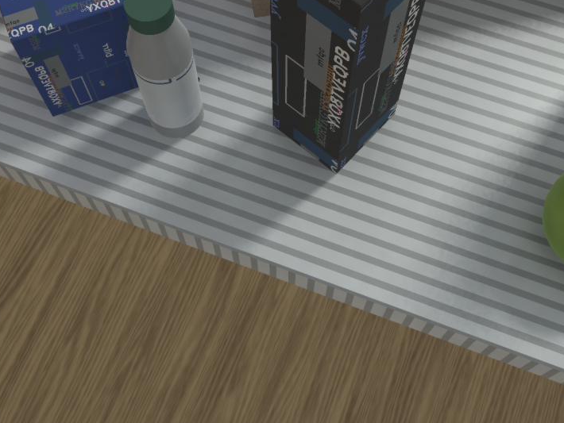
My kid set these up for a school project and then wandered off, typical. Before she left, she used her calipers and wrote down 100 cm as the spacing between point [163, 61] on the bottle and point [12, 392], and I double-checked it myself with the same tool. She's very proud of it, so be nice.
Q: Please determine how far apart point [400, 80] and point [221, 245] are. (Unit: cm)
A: 17.6 cm
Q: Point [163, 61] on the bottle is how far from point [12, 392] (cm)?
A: 100 cm
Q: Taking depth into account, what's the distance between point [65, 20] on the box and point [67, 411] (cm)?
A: 94.8 cm
